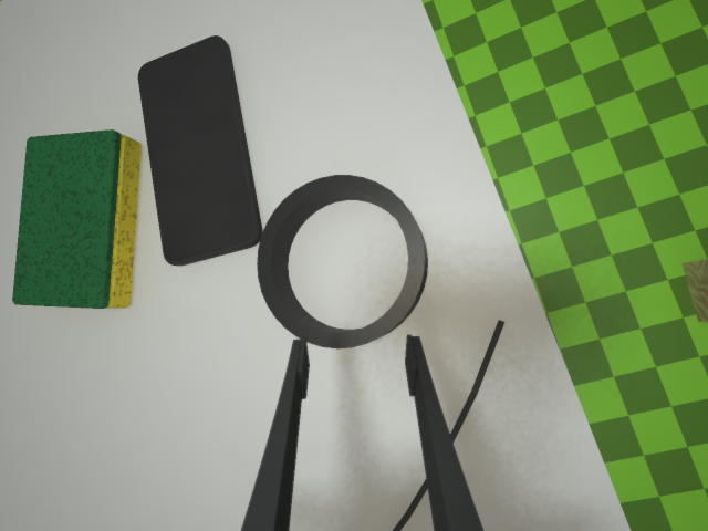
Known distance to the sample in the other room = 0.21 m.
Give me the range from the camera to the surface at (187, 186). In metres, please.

~0.26 m

